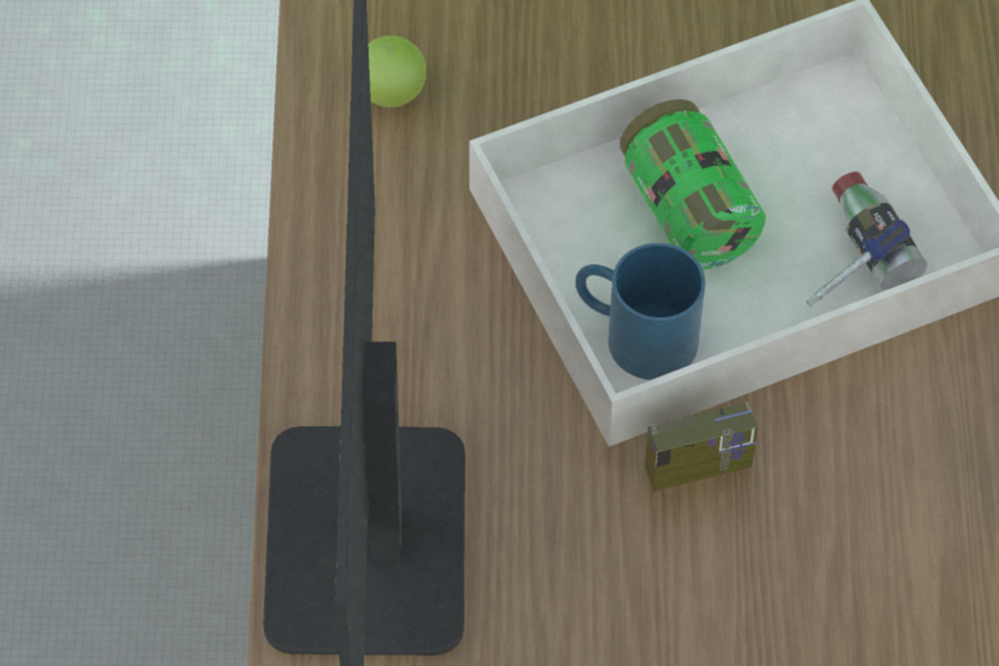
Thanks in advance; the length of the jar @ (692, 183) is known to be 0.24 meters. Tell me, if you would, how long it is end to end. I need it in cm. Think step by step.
Physical span = 24.0 cm (given)
No estimate is needed, so the answer is 24.0 cm.
